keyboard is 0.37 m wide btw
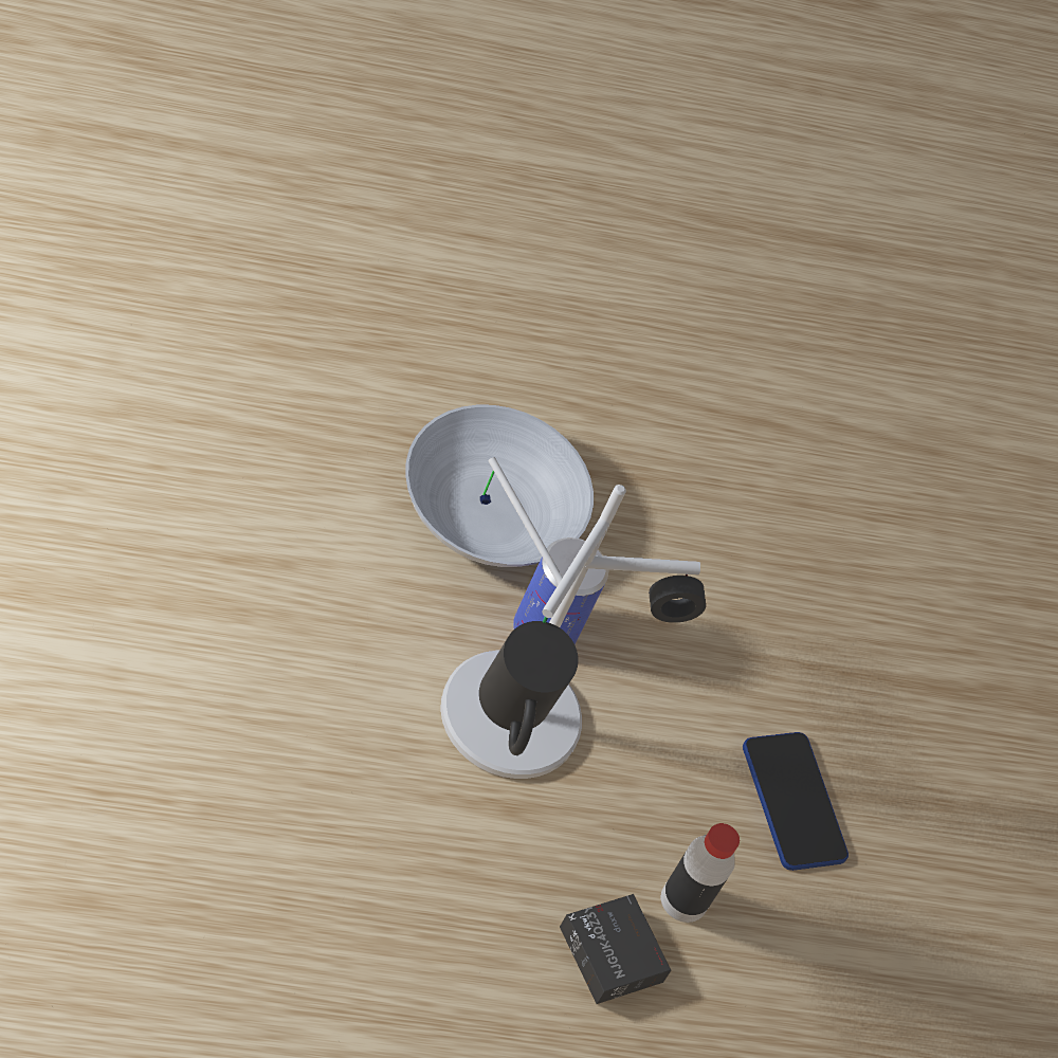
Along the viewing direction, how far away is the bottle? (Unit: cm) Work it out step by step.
Real size ≈ 4.5 cm
Endpoints: (682, 859), (723, 885)
Size in the image = √((723 - 682)² + (885 - 859)²) = 49 px
Focal length ≈ 2980 px
Depth = focal length · real size / size in the image = 2980 · 4.5 / 49 = 273.7 cm
